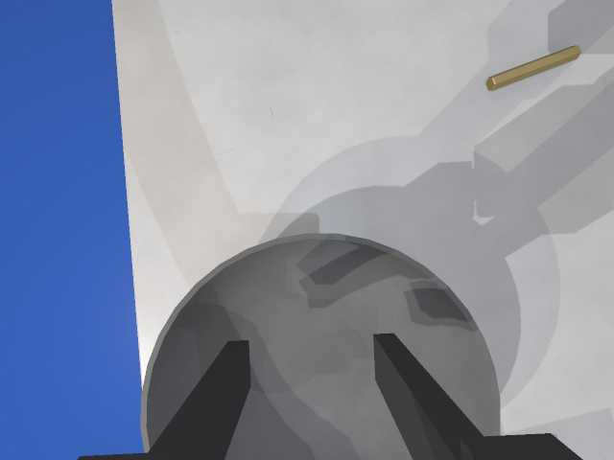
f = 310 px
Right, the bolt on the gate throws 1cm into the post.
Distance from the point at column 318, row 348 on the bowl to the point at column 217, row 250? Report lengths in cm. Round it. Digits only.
10

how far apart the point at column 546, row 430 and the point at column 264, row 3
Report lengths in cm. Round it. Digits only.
36

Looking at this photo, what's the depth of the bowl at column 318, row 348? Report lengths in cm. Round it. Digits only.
21

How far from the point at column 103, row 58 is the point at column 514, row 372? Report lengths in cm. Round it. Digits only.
135

